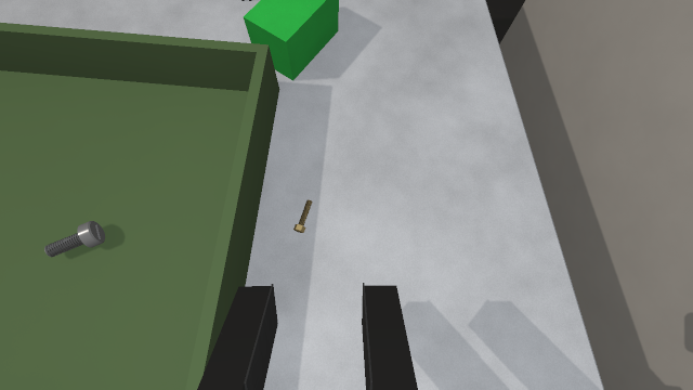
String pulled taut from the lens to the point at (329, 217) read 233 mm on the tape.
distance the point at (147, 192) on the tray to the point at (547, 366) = 274 mm
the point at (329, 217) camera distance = 233 mm
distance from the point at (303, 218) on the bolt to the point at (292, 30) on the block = 127 mm
